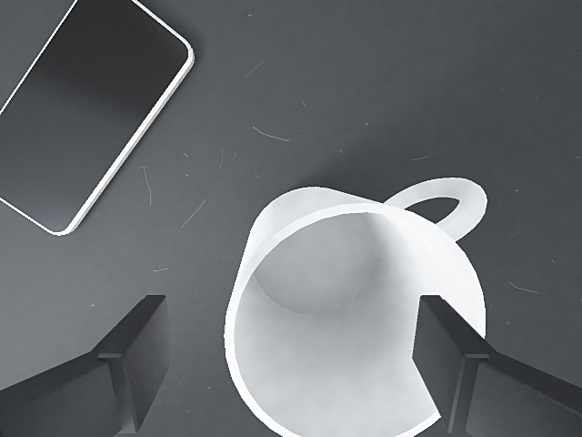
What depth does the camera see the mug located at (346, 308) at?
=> about 22.2 centimetres
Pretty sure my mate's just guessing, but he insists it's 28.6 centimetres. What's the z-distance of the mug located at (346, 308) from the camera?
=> about 22.2 centimetres
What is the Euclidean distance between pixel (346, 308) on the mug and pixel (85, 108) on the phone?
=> about 20.6 centimetres
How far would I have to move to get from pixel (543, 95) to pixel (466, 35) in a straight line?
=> about 6.7 centimetres
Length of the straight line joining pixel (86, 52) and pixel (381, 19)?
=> about 17.9 centimetres
